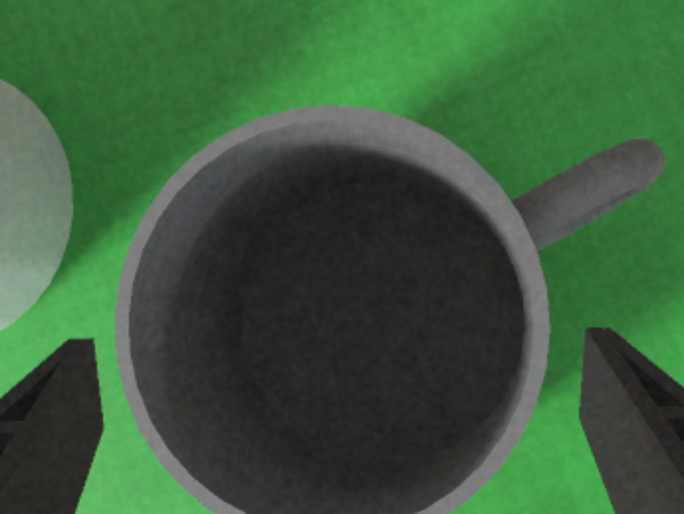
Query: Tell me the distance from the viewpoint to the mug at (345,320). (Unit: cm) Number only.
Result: 28.8
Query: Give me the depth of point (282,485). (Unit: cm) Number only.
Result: 23.2
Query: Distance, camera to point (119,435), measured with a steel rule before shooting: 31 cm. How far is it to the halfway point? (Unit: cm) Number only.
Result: 15.5
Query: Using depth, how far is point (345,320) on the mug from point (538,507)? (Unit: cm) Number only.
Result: 7.6
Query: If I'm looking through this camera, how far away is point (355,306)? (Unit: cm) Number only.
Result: 29.7
